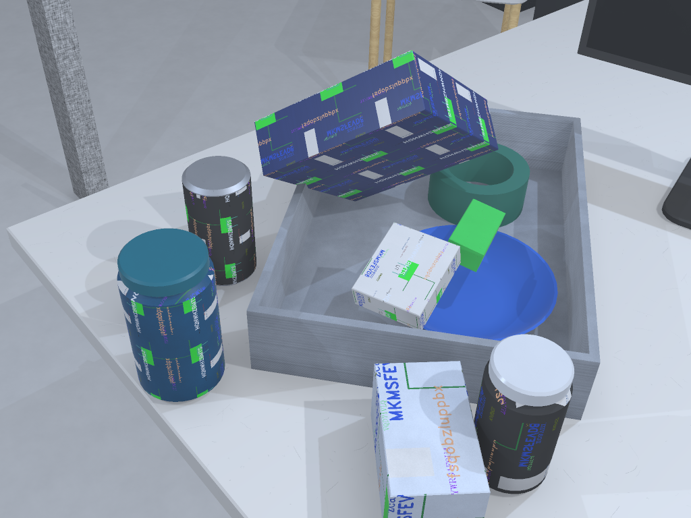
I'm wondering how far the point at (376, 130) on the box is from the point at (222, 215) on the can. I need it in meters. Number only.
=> 0.168
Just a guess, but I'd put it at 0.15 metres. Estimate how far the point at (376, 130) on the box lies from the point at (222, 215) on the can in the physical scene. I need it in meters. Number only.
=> 0.168
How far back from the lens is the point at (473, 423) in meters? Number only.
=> 0.61
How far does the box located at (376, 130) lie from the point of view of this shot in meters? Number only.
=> 0.726
